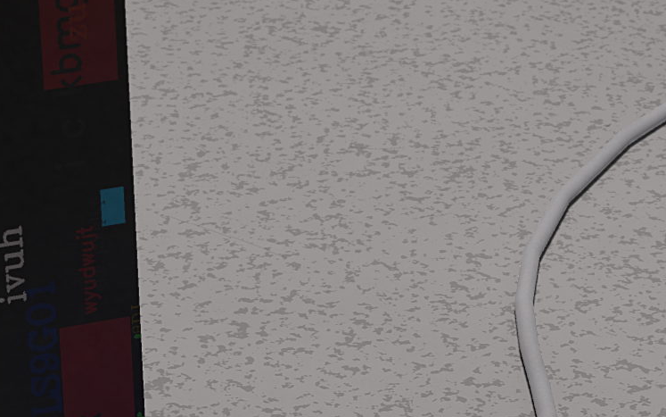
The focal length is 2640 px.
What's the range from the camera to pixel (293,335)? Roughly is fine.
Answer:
0.55 m
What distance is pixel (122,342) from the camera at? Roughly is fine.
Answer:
0.43 m
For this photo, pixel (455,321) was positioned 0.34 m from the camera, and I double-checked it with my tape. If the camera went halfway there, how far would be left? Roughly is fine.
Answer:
0.17 m
